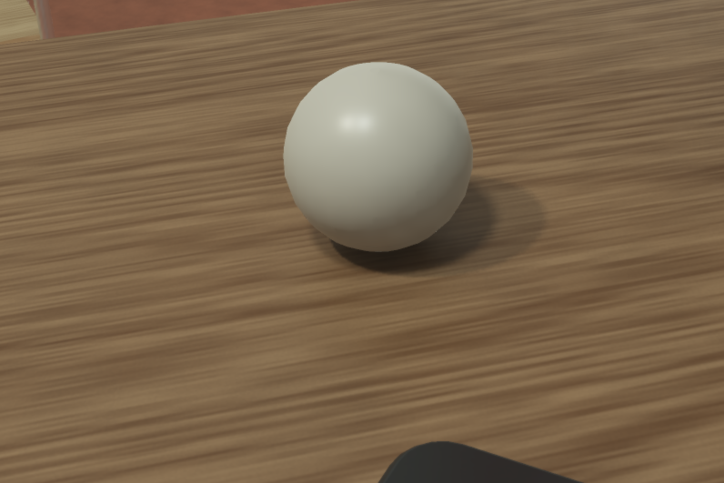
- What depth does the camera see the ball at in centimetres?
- 25.9 centimetres
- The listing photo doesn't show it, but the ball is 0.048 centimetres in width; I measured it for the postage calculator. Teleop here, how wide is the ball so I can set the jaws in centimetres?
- 0.048 centimetres can't be right. It looks like about 4.5 centimetres.
